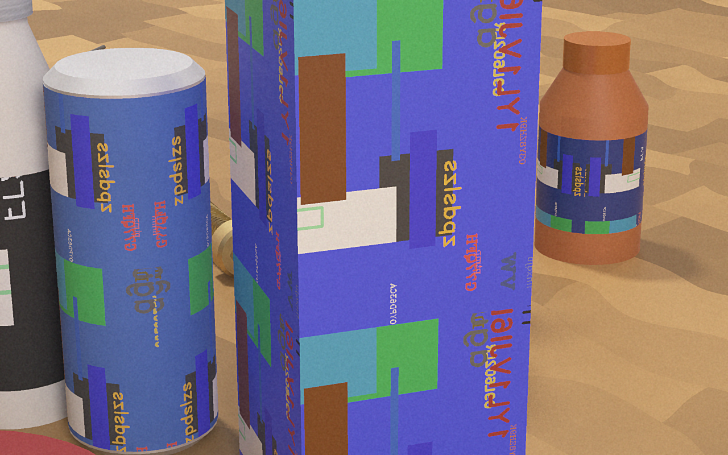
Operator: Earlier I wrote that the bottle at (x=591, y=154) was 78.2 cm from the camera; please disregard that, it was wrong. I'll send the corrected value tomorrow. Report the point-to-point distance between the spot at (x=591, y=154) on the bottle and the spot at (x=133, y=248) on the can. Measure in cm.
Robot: Roughly 26 cm.
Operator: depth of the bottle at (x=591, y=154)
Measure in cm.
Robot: Looks like 68.7 cm.
